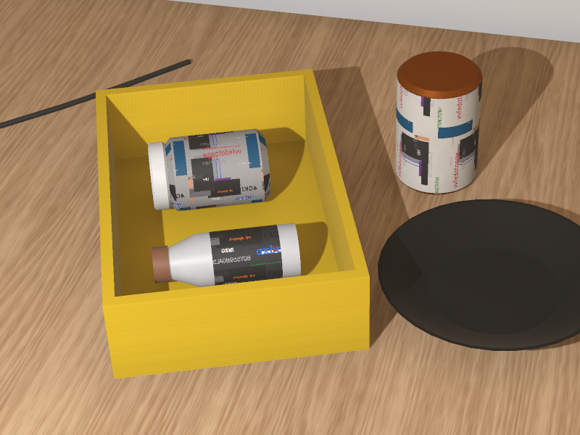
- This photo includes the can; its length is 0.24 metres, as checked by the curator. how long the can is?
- 0.24 metres
